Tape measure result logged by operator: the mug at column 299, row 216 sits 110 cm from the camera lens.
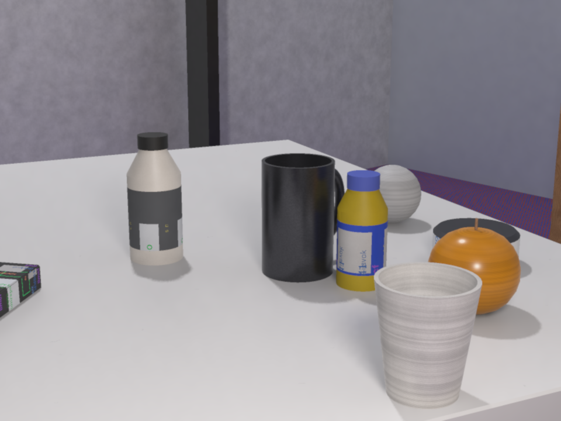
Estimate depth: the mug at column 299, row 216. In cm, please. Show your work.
Depth = 110.0 cm (your figure)
Answer: 110.0 cm
